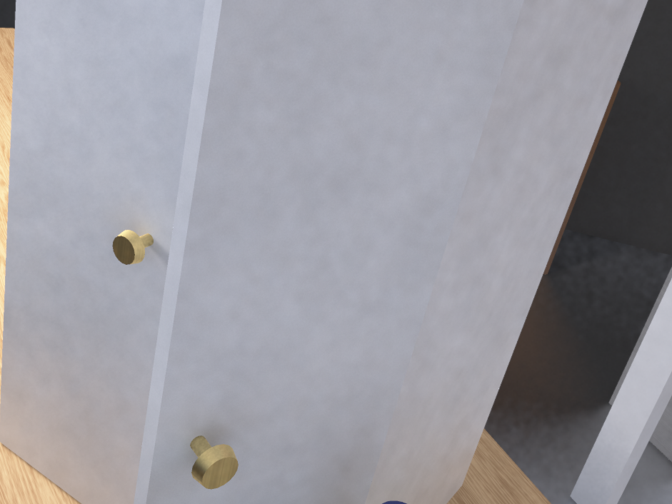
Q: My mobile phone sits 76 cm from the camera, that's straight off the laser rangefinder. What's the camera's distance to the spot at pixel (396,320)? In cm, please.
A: 60.1 cm
